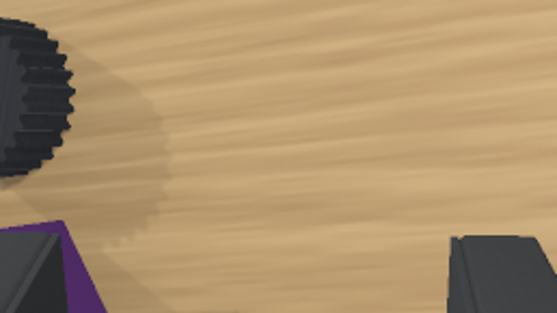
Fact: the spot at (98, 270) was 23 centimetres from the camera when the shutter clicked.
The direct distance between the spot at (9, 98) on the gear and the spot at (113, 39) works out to 3 centimetres.
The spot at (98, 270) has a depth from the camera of 23 centimetres.
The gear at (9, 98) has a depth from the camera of 22 centimetres.
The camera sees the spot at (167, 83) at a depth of 22 centimetres.
